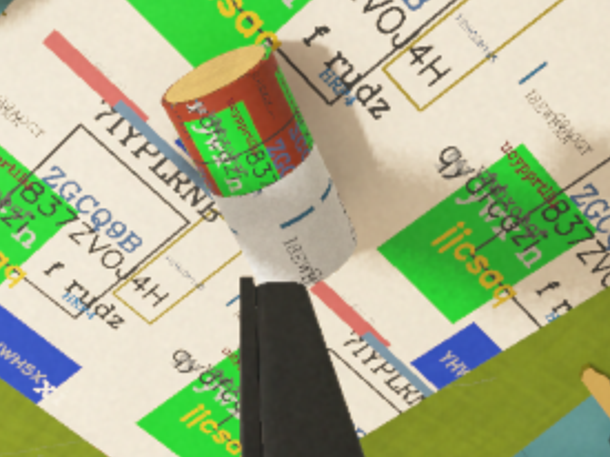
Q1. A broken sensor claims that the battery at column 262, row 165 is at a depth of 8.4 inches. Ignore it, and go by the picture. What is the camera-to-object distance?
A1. Roughly 5.9 inches from the viewpoint.

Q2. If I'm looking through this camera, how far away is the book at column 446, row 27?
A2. Looks like 6.4 inches.

